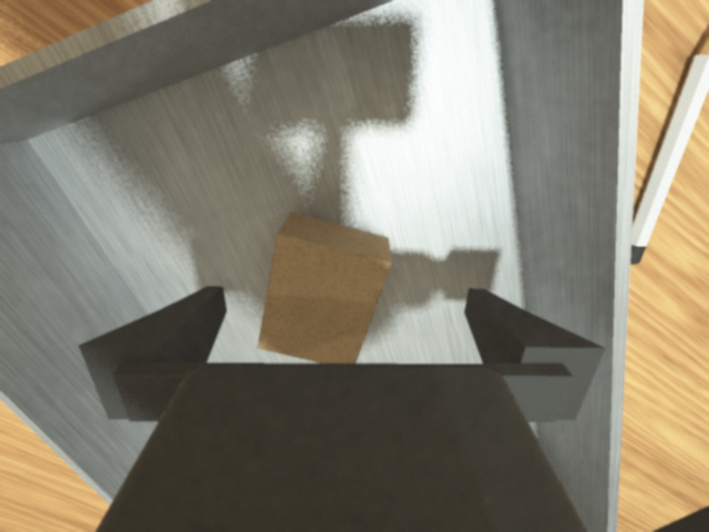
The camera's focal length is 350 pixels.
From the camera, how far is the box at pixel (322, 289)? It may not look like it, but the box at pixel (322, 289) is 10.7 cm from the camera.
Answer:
It's 10.7 cm away.
